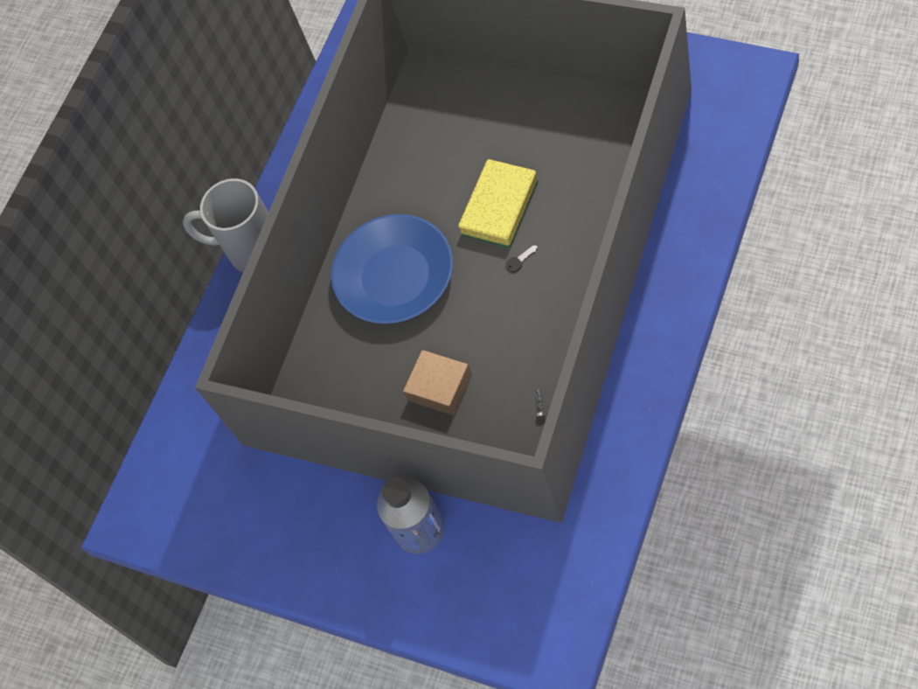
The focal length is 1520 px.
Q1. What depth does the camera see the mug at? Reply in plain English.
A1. Roughly 1.91 metres.

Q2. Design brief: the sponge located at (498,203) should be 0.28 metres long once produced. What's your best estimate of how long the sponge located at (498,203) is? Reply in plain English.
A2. 0.11 metres, roughly.

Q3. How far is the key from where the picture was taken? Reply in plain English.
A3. Close to 1.87 metres.

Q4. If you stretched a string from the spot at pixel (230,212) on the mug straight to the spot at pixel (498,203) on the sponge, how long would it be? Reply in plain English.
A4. Estimated: 0.34 metres.

